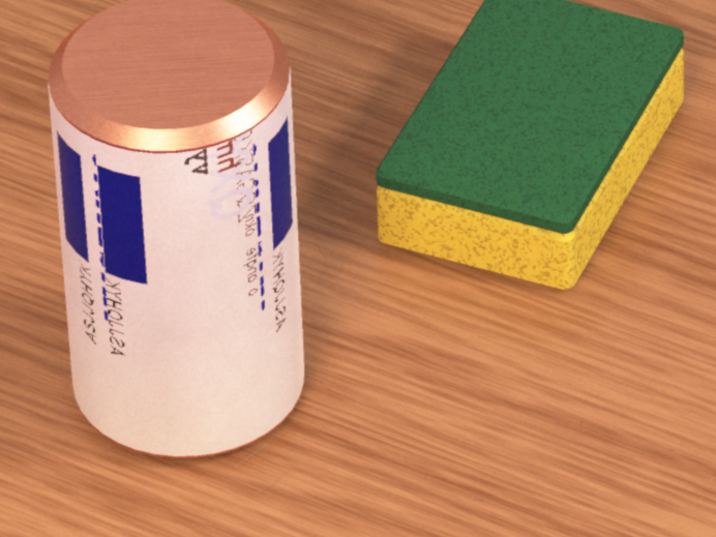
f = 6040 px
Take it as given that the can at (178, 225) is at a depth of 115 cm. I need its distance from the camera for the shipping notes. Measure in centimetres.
115 cm

